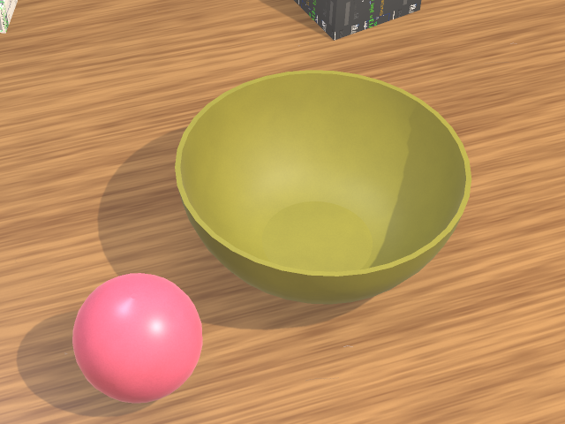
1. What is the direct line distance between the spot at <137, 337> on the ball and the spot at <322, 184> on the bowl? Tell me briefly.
~19.7 centimeters
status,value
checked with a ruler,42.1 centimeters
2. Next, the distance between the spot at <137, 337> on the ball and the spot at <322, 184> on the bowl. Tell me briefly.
Based on your figure, 42.1 centimeters.
